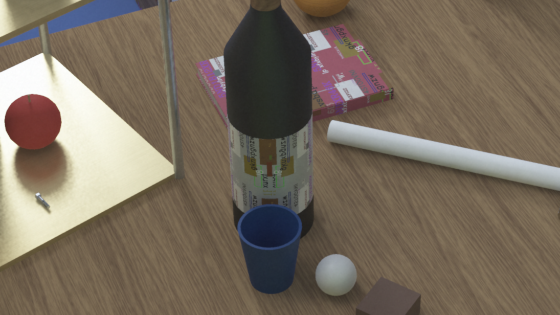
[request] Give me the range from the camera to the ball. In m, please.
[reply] Approx. 1.62 m.
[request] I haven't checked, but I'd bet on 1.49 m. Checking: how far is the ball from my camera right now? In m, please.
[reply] Approx. 1.62 m.
